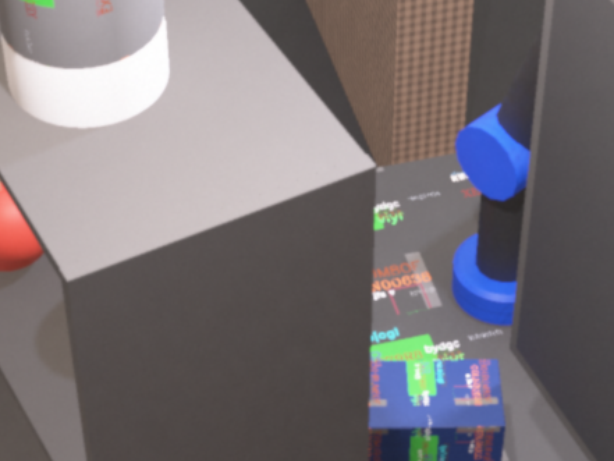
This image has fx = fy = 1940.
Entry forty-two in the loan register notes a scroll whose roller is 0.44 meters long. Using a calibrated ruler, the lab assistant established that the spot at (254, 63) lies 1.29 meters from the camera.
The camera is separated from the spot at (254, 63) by 1.29 meters.
